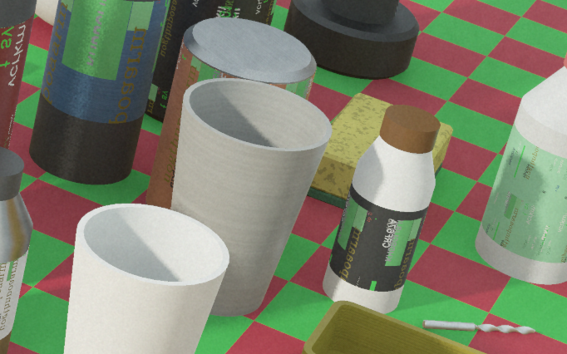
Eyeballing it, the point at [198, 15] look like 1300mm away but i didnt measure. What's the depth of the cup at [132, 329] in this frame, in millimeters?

825mm.

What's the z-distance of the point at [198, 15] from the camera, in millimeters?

1150mm.

